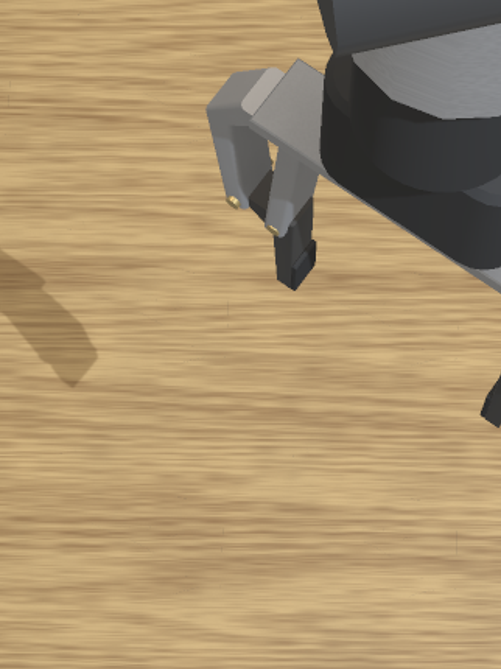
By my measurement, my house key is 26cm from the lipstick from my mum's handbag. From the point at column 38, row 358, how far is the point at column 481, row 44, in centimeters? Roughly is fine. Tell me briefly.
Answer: The distance is about 123cm.
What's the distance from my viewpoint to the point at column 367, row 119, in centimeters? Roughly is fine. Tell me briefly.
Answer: The camera is 49cm from the point at column 367, row 119.
